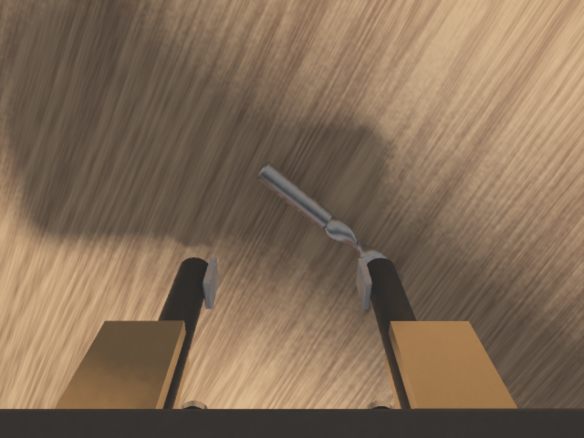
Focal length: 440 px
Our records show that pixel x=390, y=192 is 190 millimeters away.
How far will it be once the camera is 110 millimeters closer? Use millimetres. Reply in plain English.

That comes to 80 millimeters.

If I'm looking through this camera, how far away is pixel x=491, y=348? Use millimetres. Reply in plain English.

220 millimeters from the camera.

